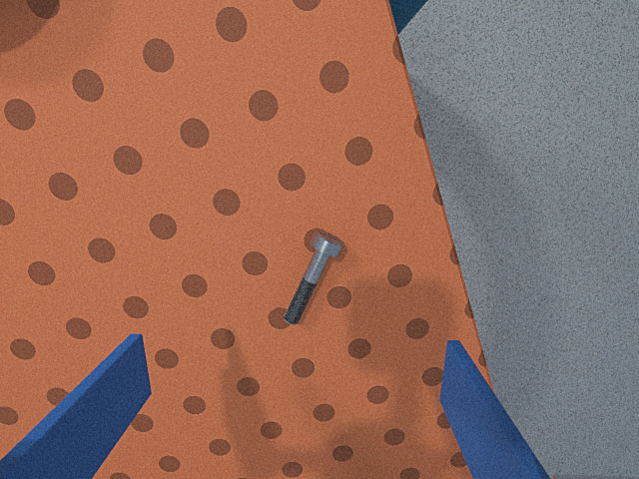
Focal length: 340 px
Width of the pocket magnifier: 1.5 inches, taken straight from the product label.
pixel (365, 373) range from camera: 7.2 inches
